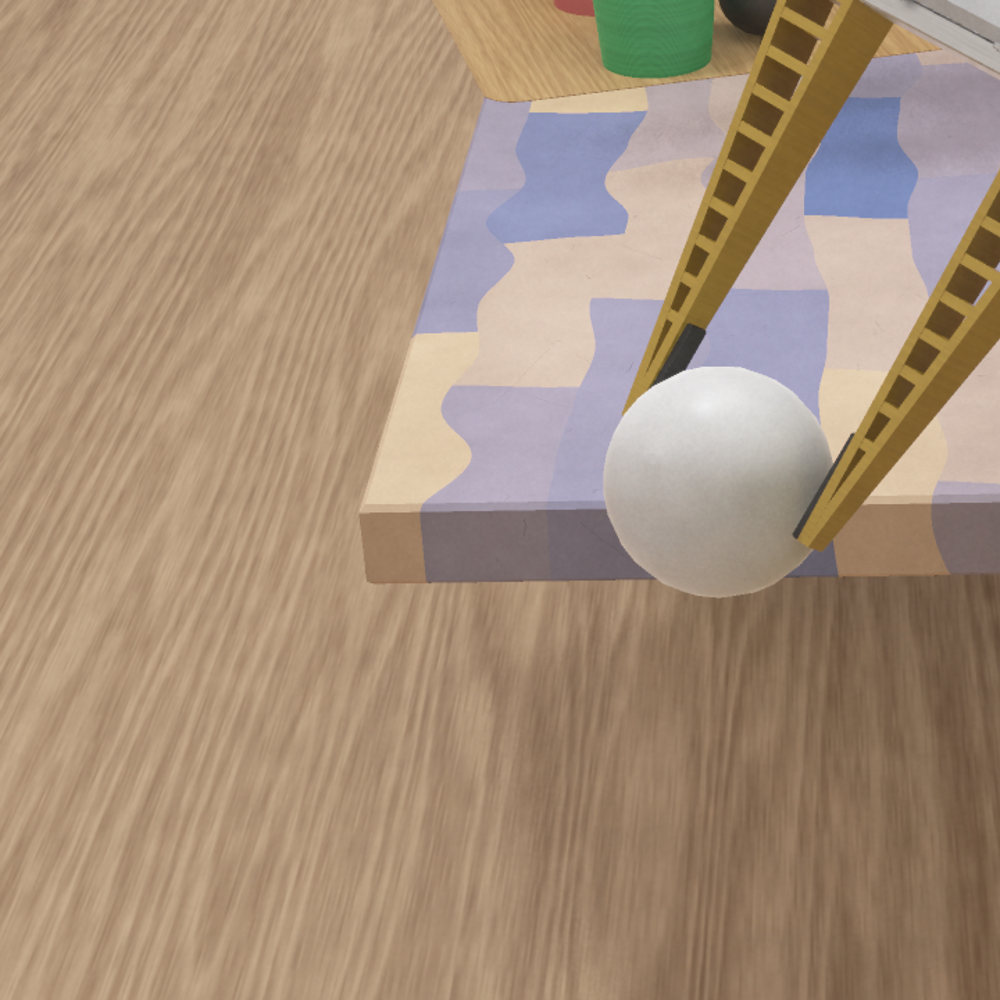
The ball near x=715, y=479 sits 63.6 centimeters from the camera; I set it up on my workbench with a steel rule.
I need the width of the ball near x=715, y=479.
5 centimeters
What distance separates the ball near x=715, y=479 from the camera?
63.6 centimeters
